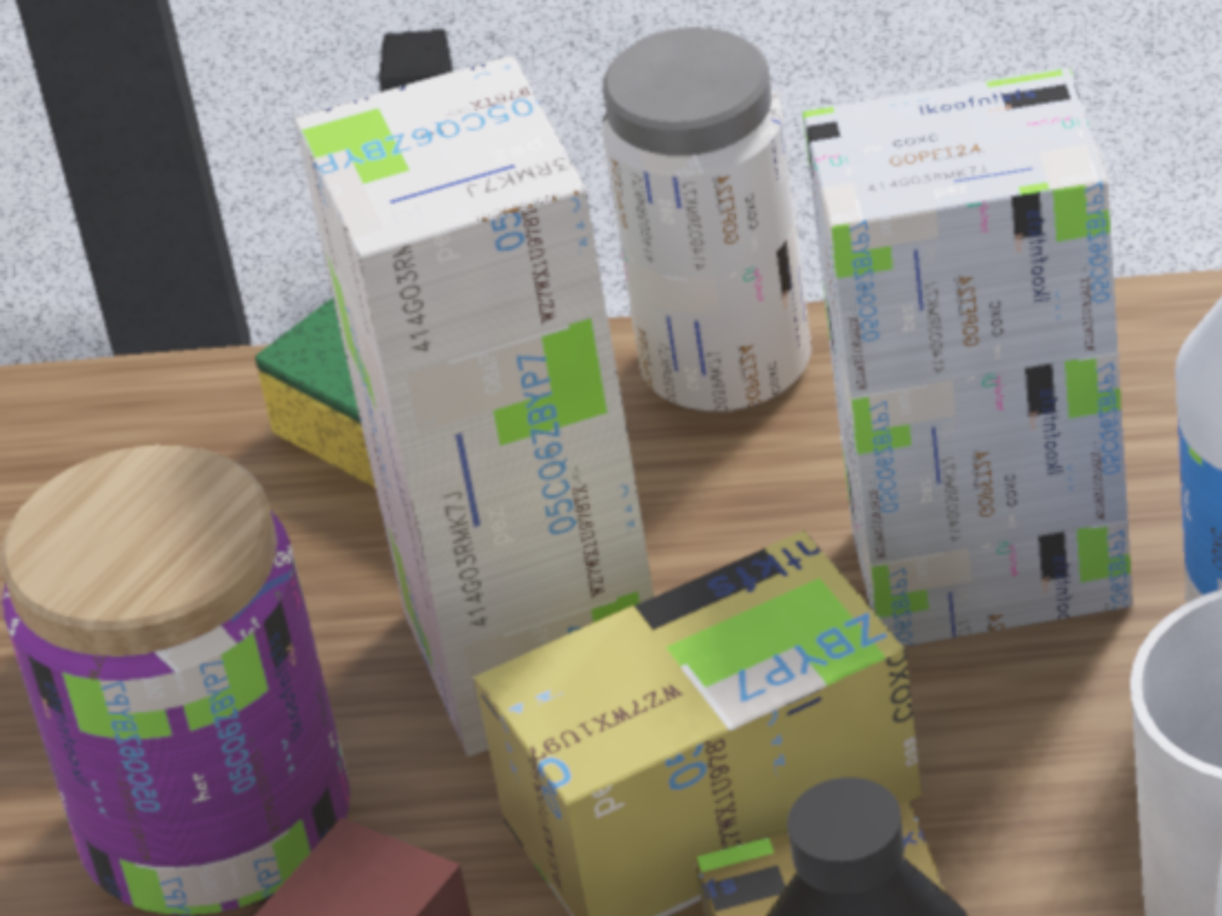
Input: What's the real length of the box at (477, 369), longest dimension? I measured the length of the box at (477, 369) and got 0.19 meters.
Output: 0.19 meters
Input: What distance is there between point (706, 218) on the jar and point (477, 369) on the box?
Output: approx. 0.17 meters
